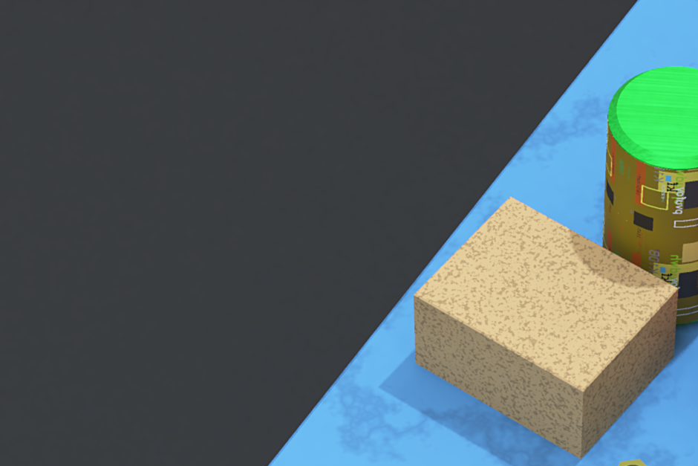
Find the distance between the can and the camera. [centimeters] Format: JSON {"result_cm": 155}
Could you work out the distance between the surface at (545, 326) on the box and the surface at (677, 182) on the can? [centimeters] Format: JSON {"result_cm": 9}
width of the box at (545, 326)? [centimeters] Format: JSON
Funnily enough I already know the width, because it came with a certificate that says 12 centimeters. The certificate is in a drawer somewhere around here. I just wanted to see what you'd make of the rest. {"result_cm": 12}
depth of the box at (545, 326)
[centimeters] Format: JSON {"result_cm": 165}
